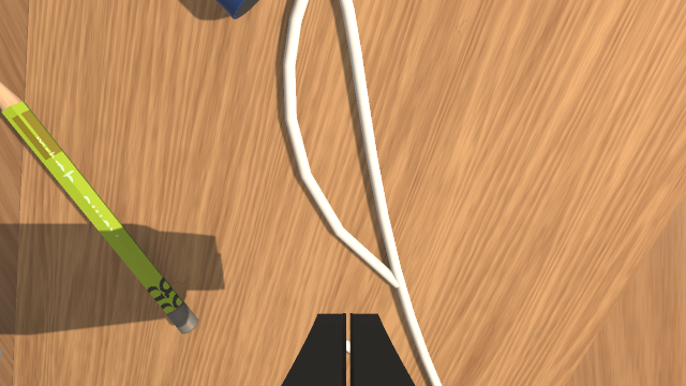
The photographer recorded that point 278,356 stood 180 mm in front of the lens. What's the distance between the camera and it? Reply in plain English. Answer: Point 278,356 sits 180 mm from the camera.
